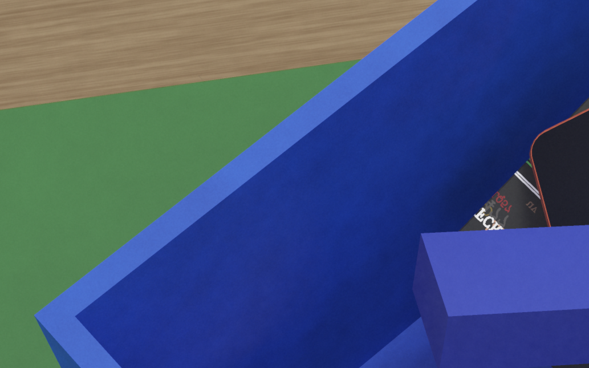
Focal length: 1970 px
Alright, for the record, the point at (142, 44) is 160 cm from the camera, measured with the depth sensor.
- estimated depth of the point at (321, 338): 90.7 cm
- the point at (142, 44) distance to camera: 160 cm
